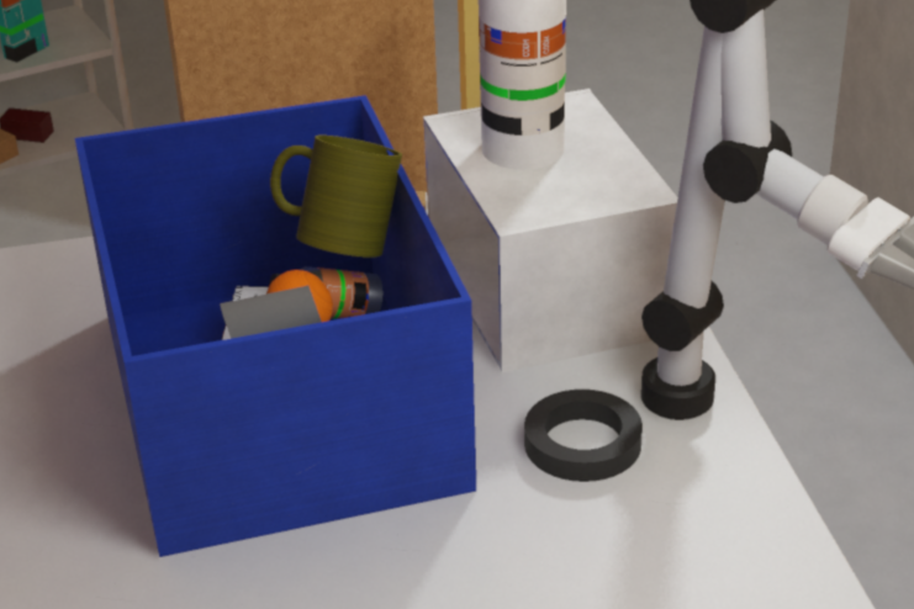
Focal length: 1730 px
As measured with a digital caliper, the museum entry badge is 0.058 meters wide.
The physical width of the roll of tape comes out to 0.11 meters.
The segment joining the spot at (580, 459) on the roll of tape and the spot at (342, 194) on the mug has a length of 0.34 meters.
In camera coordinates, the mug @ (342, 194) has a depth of 1.65 meters.
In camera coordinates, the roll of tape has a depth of 1.64 meters.
